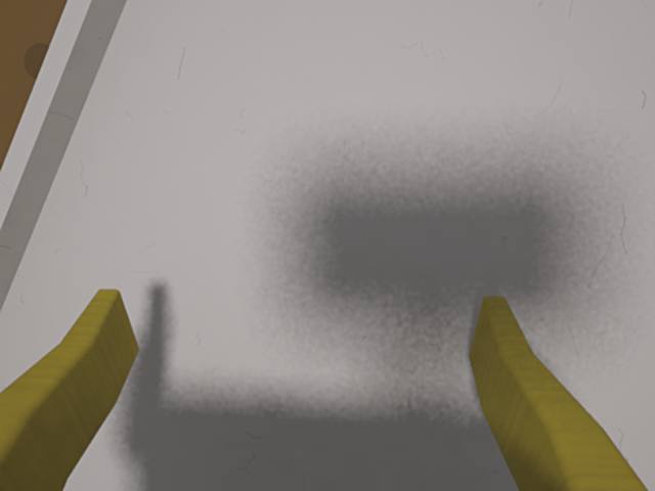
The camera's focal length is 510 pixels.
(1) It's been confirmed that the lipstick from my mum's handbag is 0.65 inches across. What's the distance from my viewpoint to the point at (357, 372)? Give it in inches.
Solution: 6
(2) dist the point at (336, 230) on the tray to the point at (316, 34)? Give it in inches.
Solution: 2
